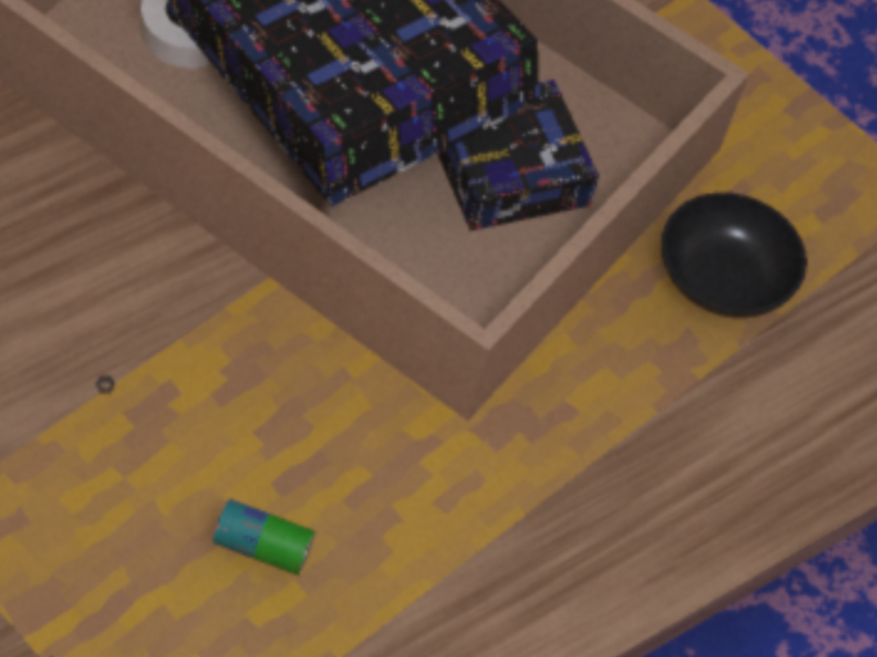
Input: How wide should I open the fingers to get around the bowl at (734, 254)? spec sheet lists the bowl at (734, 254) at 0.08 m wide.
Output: 0.08 m
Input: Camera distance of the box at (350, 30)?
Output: 1.47 m
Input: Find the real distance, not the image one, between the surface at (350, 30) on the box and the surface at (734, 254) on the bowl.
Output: 0.26 m
